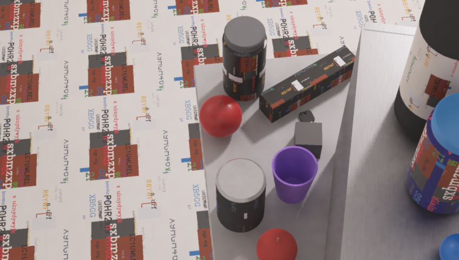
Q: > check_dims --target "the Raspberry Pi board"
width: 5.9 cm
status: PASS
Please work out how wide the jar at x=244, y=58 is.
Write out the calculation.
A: Depth ~ 127.6 cm
Edge pixels: (222, 58), (266, 58)
Apparent size = 266 - 222 = 44 px
Focal length ~ 790 px
Real size = depth * apparent size / focal length = 127.6 * 44 / 790 = 7.1 cm
